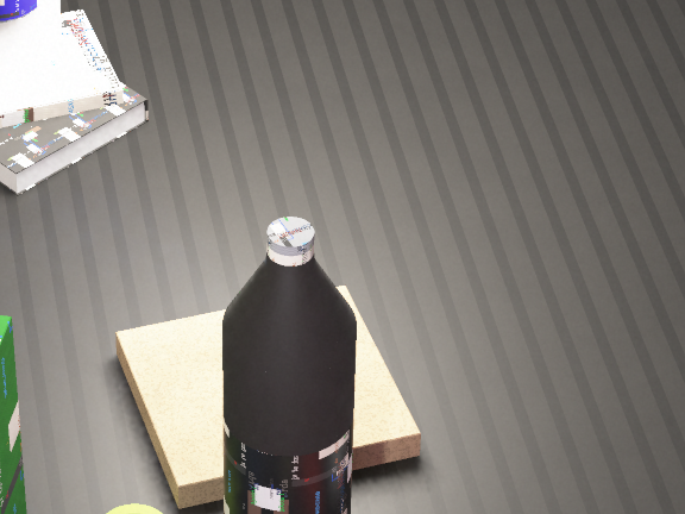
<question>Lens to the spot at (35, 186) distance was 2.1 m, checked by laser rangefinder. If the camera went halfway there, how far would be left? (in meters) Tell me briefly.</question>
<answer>That comes to 1.05 m.</answer>
